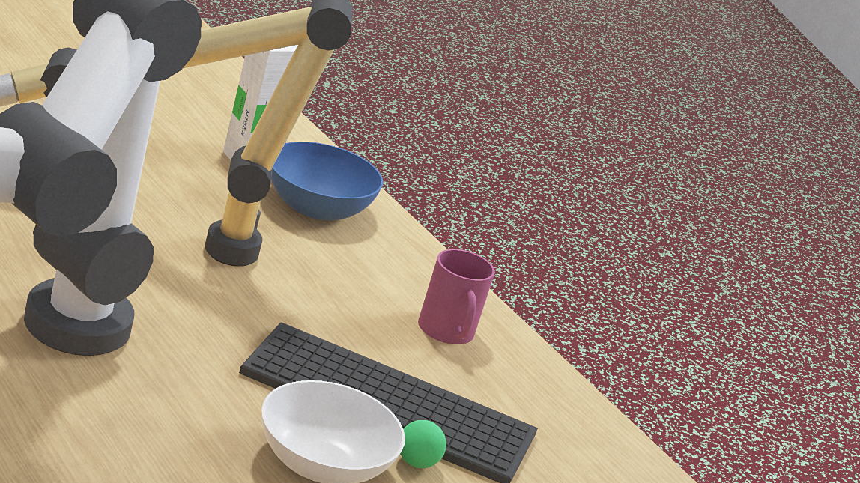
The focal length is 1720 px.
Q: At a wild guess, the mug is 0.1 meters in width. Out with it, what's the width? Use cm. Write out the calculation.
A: Depth ≈ 228.9 cm
Edges: (428, 287), (483, 305)
Apparent size = √((483 − 428)² + (305 − 287)²) = 58 px
Real size = depth × apparent size / focal length = 228.9 × 58 / 1720 = 7.7 cm
